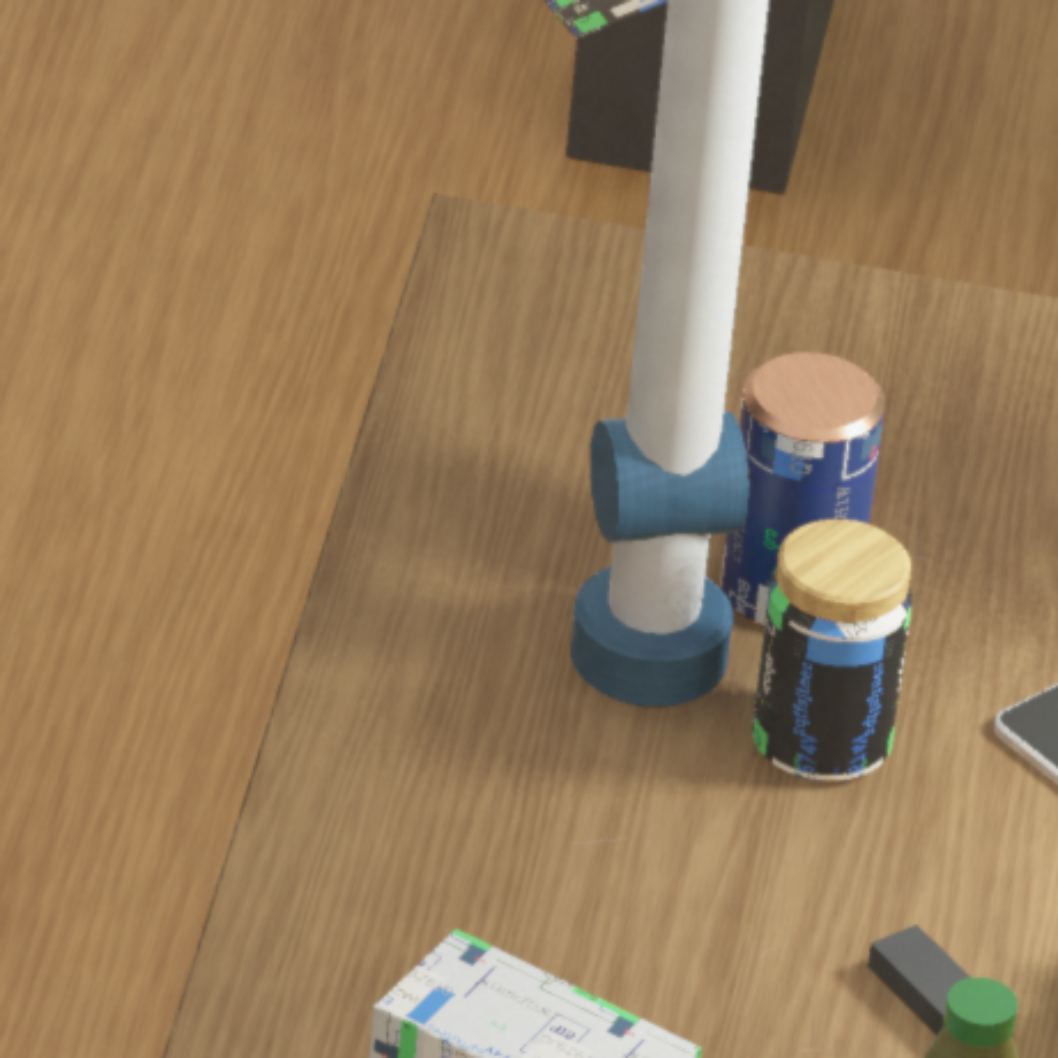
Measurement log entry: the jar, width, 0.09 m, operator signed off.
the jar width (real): 0.09 m
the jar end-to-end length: 0.17 m
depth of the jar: 4.98 m
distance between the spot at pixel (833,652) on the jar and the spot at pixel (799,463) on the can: 0.16 m
